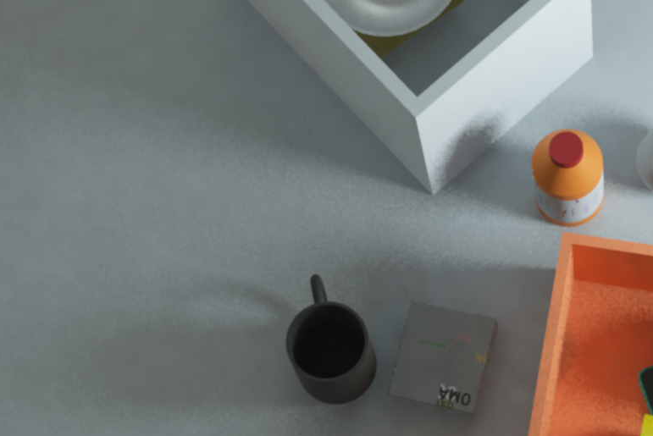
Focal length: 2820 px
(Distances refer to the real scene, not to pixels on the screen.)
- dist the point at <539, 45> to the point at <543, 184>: 0.4 feet
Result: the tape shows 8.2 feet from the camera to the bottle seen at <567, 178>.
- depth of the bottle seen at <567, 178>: 8.2 feet
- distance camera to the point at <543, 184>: 8.3 feet
